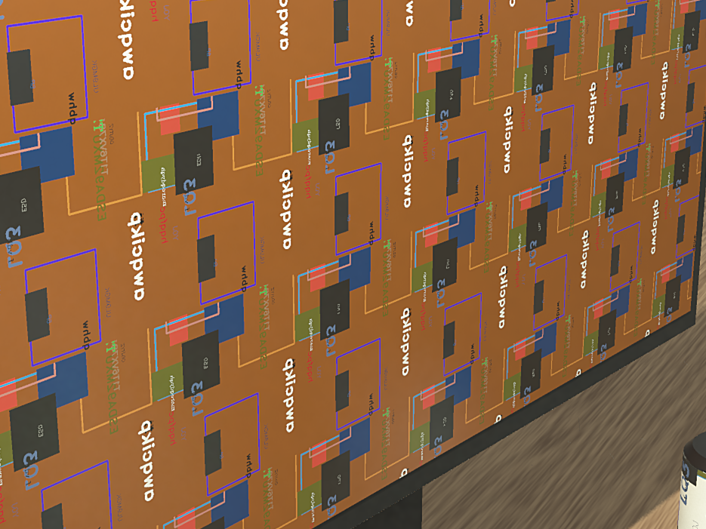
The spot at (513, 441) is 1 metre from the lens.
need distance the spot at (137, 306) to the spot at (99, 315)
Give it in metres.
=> 0.017 metres
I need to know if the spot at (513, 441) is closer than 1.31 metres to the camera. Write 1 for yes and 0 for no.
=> 1
